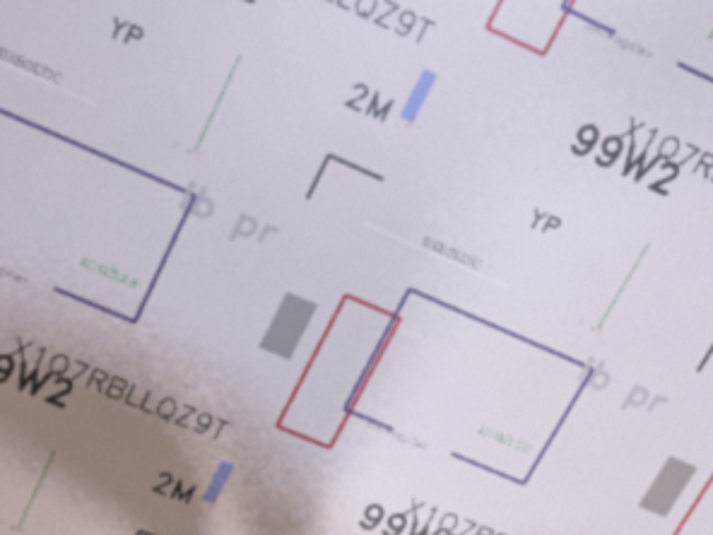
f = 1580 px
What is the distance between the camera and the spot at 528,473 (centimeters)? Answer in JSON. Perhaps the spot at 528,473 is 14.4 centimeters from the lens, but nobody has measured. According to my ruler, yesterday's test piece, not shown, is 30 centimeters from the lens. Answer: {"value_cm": 20.2}
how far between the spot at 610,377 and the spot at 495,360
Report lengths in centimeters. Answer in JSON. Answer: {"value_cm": 1.5}
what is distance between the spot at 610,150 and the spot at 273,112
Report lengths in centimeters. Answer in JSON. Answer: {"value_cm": 4}
